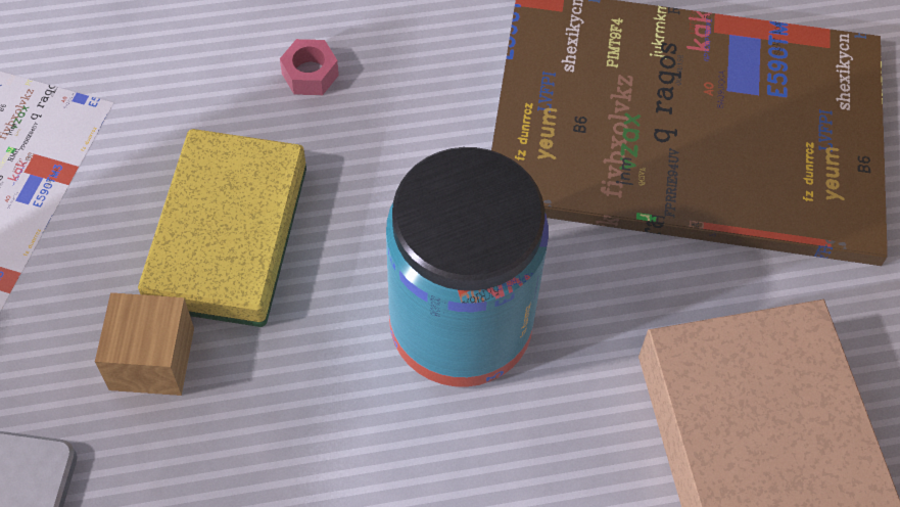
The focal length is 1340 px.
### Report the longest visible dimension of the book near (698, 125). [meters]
0.243

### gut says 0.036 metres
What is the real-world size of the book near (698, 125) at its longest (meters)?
0.243

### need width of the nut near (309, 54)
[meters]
0.036

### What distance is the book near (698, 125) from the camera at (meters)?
0.843

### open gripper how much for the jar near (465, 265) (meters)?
0.078

